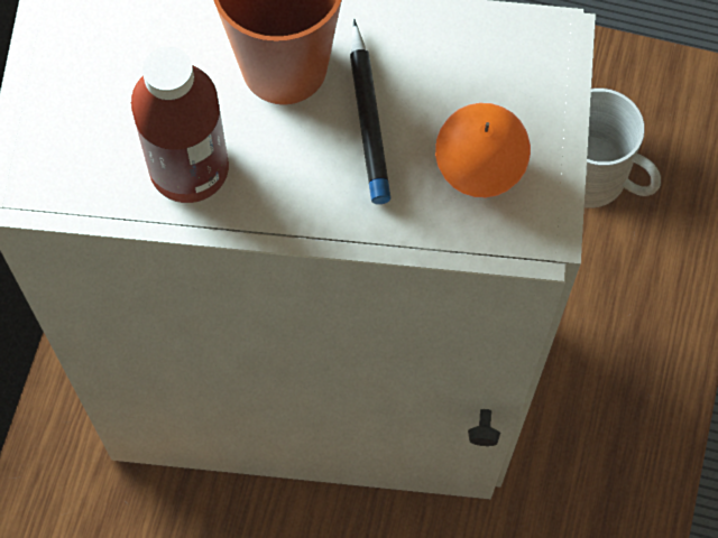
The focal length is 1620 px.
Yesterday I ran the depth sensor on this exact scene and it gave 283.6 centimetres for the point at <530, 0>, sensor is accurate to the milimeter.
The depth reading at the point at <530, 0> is 283.6 centimetres.
